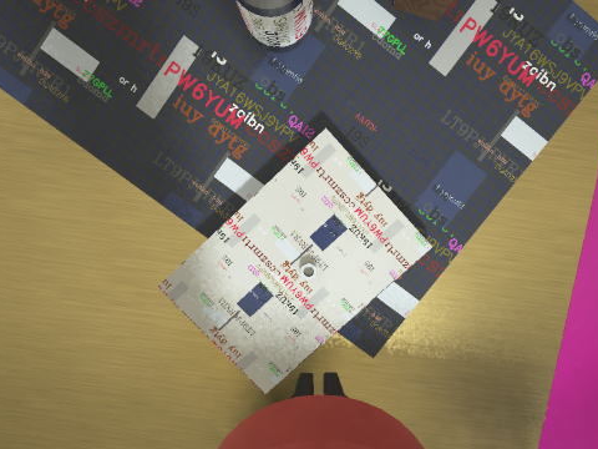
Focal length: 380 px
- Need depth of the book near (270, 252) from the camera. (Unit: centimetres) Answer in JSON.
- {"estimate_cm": 32.2}
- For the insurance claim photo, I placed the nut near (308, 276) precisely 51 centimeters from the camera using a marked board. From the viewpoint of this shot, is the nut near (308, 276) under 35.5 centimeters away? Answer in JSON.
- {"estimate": false}
